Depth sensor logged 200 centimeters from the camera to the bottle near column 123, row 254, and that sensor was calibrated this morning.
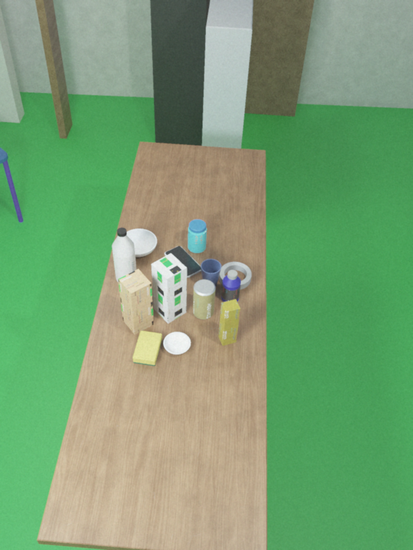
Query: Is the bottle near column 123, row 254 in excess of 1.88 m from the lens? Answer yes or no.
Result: yes
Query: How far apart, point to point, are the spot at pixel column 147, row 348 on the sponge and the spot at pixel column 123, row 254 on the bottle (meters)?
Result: 0.35 m
